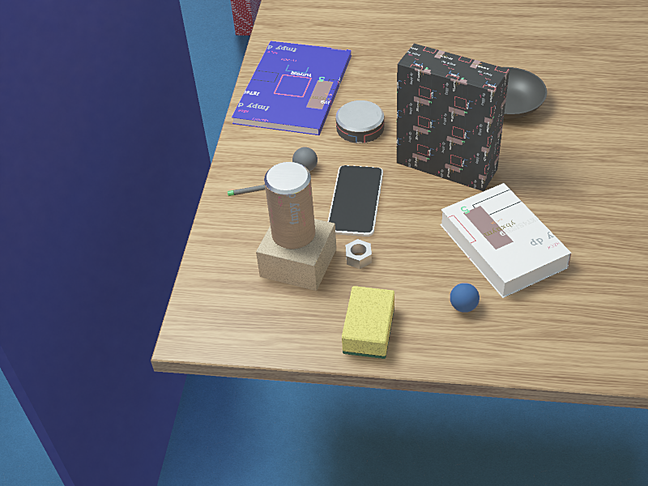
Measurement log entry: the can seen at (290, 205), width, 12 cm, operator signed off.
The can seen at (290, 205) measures 12 cm across.
